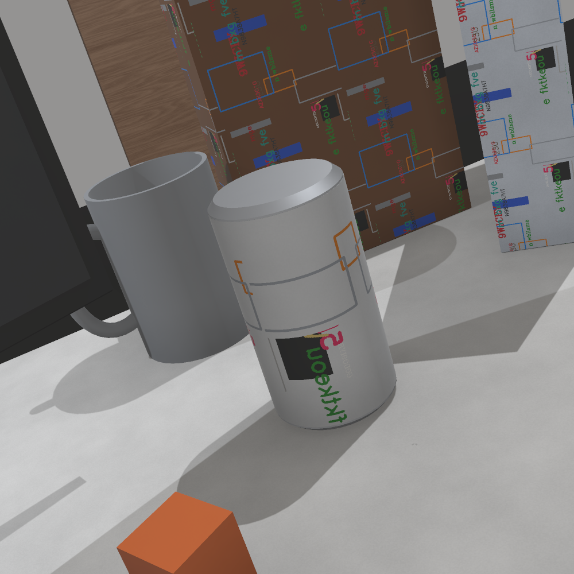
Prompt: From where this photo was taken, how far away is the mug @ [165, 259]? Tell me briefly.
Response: 46.2 centimetres.

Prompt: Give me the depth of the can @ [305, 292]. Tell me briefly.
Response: About 34.8 centimetres from the camera.

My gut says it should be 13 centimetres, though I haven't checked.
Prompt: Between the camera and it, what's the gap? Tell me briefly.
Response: Looks like 34.8 centimetres.

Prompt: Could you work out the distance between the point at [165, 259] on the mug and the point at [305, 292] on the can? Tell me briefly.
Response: Roughly 14.1 centimetres in a straight line.

